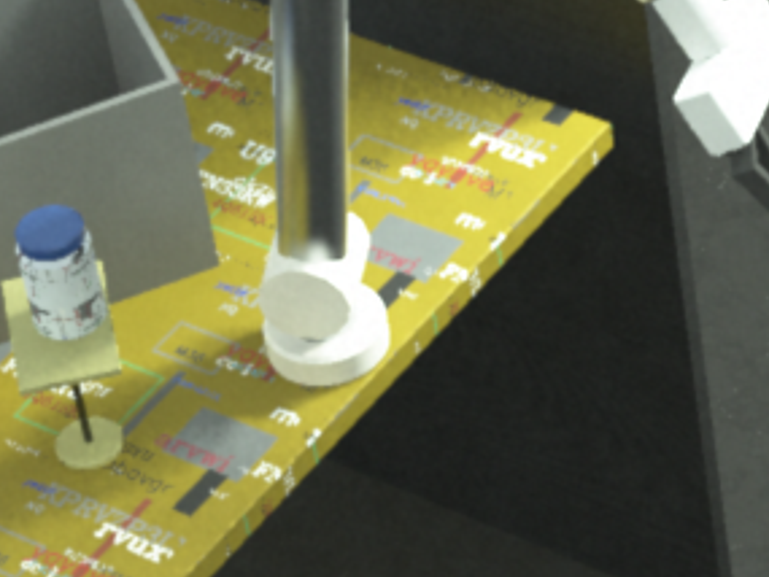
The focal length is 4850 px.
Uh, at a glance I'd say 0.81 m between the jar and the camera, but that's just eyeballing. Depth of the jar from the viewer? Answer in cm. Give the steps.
Real size ≈ 11.5 cm
Opposite edges: (44, 209), (76, 337)
Apparent size = √((76 - 44)² + (337 - 209)²) = 132 px
Distance = focal length × real size / apparent size = 4850 × 11.5 / 132 = 422.5 cm
